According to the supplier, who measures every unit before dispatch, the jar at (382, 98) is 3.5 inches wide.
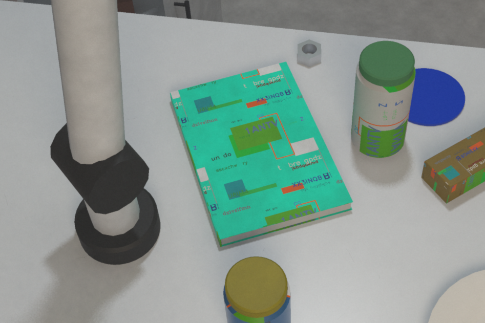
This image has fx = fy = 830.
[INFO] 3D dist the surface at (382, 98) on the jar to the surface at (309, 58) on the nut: 11.1 inches
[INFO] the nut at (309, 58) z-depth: 61.6 inches
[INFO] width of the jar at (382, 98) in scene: 3.5 inches
